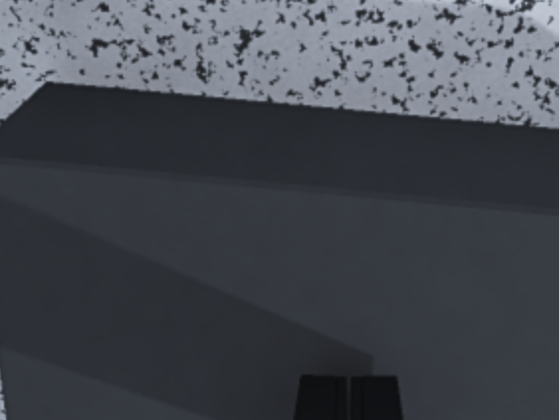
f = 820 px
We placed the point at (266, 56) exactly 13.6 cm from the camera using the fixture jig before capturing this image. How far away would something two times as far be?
That would be 27.2 cm.
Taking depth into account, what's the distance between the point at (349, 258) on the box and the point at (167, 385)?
The Euclidean distance from the point at (349, 258) on the box to the point at (167, 385) measures 3.8 cm.
